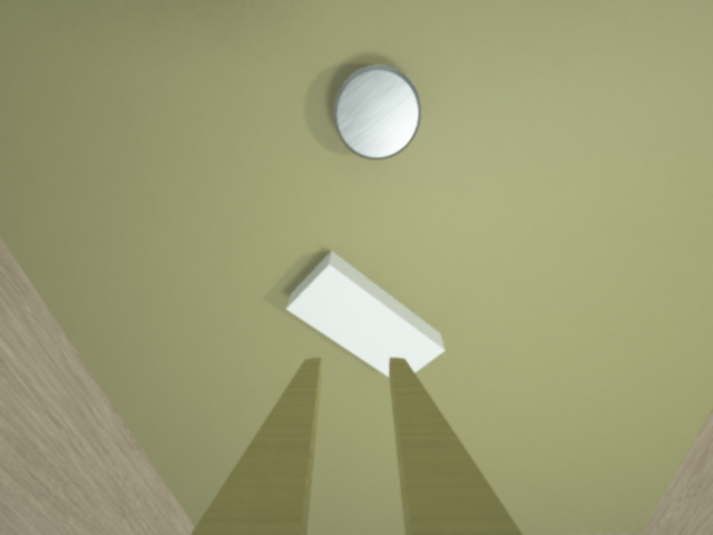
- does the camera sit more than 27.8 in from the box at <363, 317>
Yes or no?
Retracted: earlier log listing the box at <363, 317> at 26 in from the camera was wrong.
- no
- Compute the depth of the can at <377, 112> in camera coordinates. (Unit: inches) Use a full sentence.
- In camera coordinates, the can at <377, 112> has a depth of 13.4 in.
